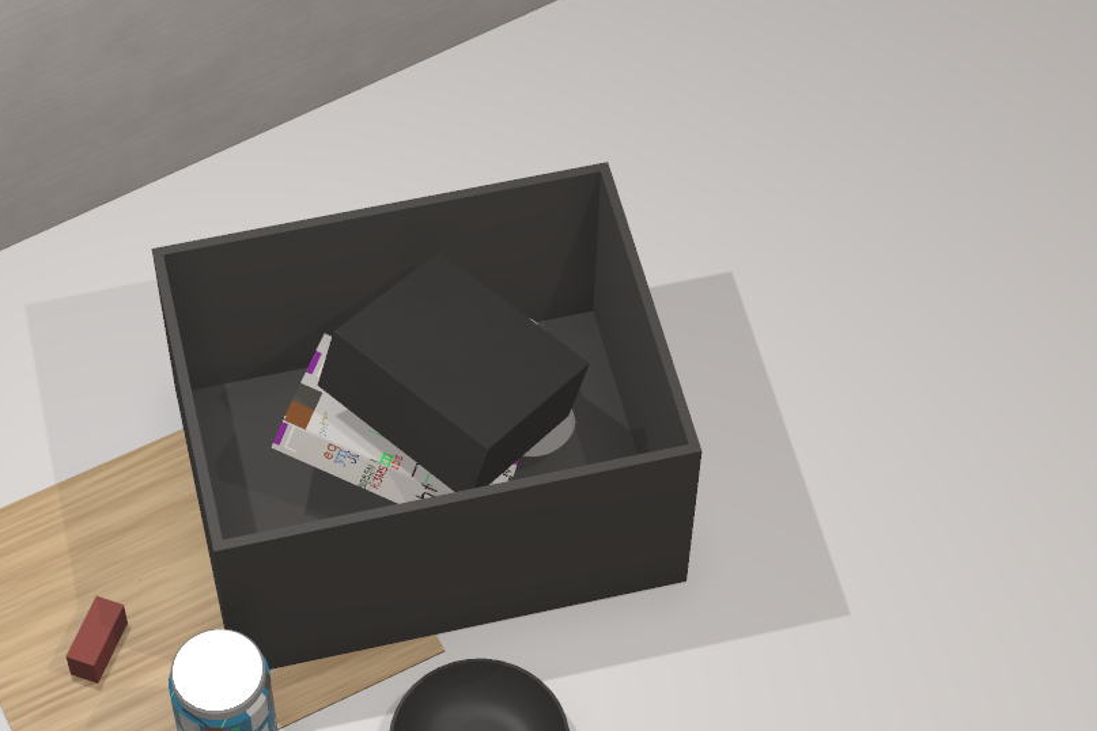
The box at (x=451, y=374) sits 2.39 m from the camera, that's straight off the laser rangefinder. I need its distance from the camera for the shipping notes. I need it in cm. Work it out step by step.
Distance ≈ 239.0 cm (as stated)
So the depth is 239.0 cm.
